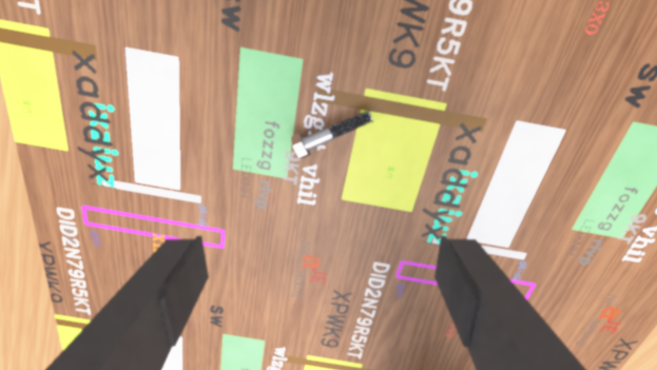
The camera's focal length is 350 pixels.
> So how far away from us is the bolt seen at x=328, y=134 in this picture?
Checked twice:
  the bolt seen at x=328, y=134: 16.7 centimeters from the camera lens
16.7 centimeters
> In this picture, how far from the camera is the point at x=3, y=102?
17.7 centimeters
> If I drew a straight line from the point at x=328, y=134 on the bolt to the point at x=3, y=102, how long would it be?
16.4 centimeters
